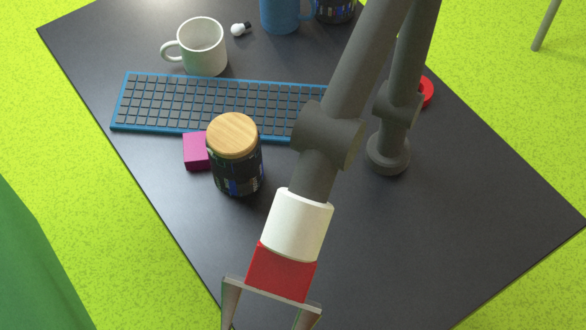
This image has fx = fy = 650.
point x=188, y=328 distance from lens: 1605 mm
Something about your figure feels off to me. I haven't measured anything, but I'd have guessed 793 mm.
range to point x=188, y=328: 1605 mm
